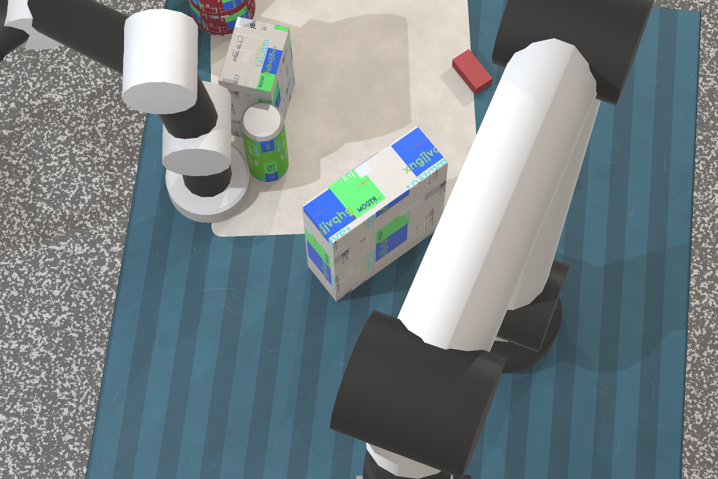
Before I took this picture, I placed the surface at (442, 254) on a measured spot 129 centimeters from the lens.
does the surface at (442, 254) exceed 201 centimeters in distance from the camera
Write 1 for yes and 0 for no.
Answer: 0
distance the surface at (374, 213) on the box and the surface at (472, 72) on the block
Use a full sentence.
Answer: Measured in 3D, the distance from the surface at (374, 213) on the box to the surface at (472, 72) on the block is 31 centimeters.
